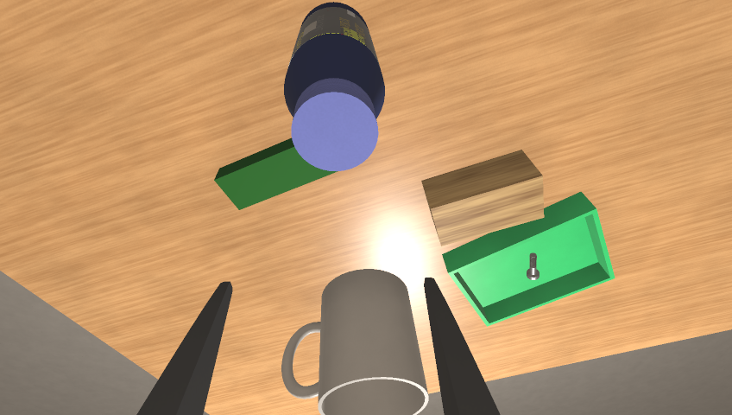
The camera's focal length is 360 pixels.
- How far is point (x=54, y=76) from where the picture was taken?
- 22 cm or so.
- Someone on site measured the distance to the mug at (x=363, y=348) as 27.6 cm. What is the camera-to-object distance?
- The camera is 27.6 cm from the mug at (x=363, y=348).
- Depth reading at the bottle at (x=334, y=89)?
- 11.6 cm from the camera.
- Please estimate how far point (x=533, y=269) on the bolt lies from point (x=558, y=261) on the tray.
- 2.9 cm
